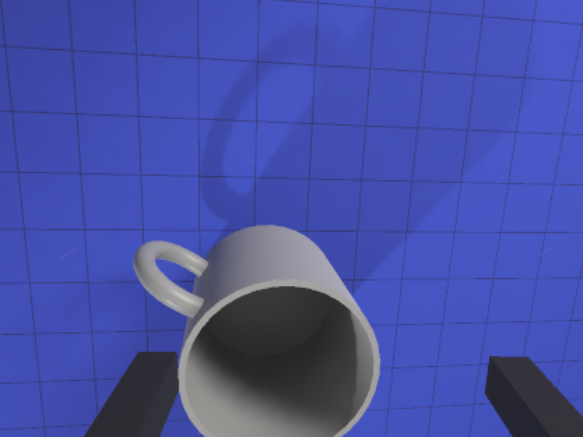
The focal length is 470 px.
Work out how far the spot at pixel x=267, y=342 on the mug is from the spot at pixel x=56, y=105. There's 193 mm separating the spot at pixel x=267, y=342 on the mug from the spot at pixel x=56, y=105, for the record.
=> 193 mm.
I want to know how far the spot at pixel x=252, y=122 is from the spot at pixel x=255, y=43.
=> 44 mm.
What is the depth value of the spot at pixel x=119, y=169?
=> 279 mm.
